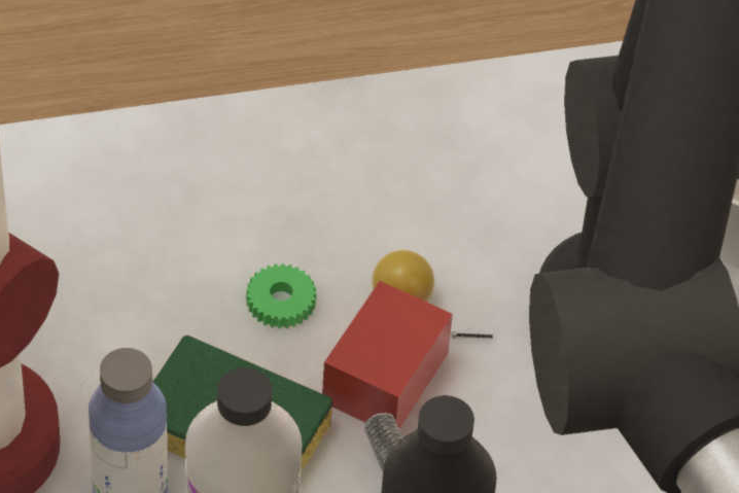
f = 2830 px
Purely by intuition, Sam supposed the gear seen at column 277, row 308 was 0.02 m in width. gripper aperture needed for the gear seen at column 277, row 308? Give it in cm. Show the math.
Depth ≈ 178.8 cm
Edges: (246, 296), (315, 296)
Size in the image = 315 - 246 = 69 px
Actual size = depth · size in the image / focal length = 178.8 · 69 / 2830 = 4.4 cm
